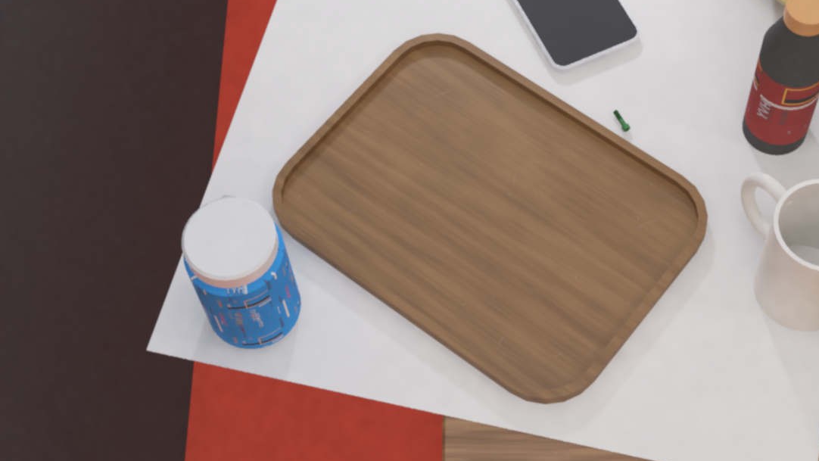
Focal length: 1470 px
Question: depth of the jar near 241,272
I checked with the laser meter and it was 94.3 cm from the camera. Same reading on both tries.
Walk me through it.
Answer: Depth = 94.3 cm (from the question)
No estimate is needed, so the answer is 94.3 cm.
